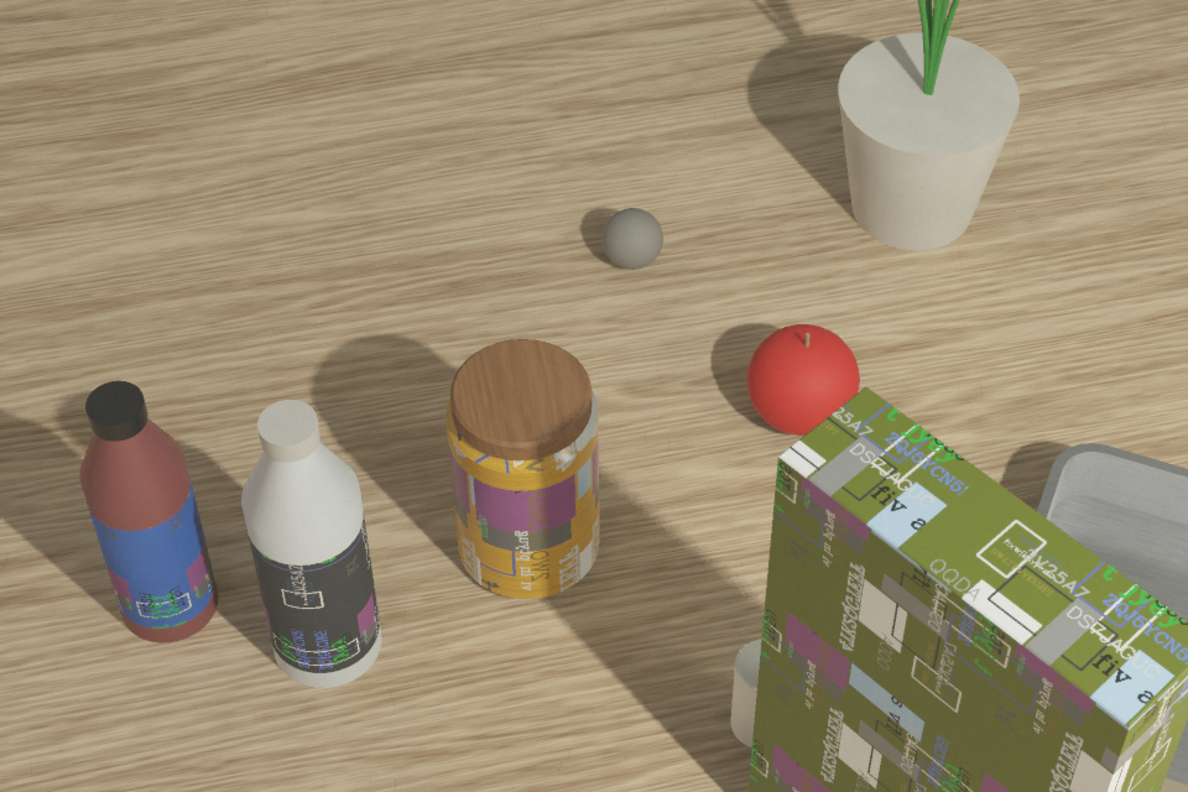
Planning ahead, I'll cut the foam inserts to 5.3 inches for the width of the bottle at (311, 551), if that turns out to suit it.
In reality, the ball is 1.5 inches wide.
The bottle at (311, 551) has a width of 2.4 inches.
